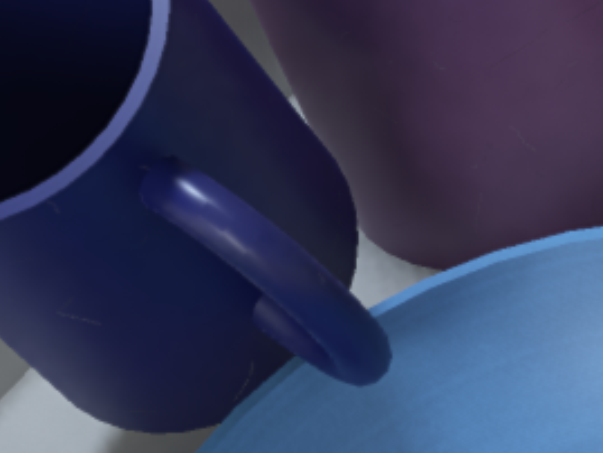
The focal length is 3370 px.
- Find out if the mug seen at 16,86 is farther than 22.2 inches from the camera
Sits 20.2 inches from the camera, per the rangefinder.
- no
